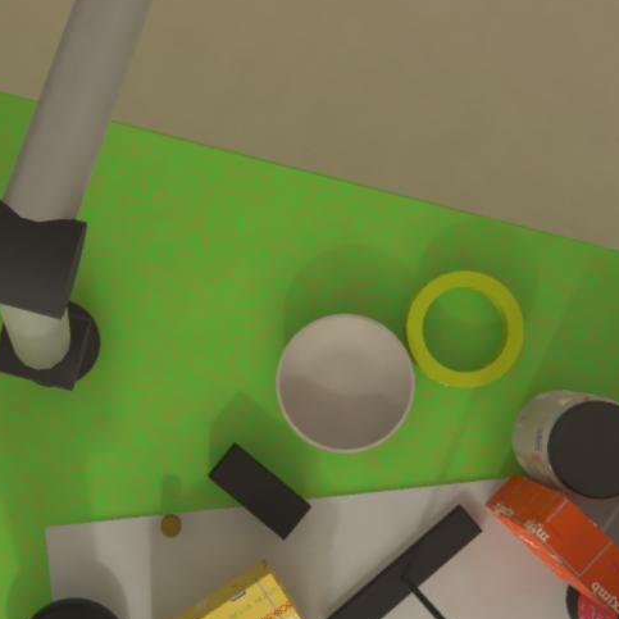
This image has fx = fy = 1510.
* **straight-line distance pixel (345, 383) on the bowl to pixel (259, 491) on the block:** 12 centimetres
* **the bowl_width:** 12 centimetres
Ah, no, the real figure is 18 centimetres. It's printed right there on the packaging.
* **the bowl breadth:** 18 centimetres
